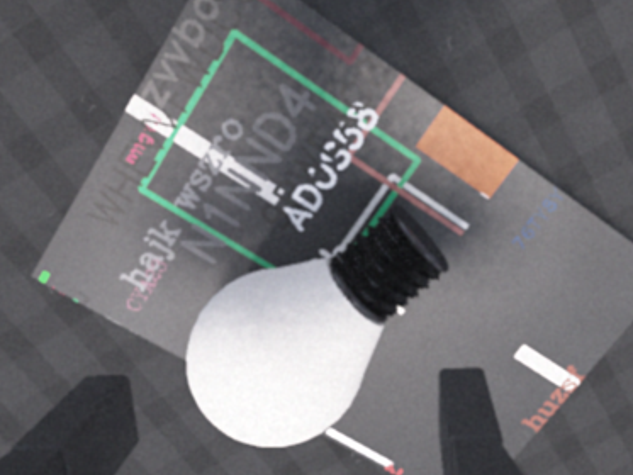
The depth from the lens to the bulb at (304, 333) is 15.9 centimeters.
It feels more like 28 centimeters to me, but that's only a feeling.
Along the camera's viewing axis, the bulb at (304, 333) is 15.9 centimeters out.
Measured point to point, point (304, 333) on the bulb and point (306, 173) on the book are 5.7 centimeters apart.
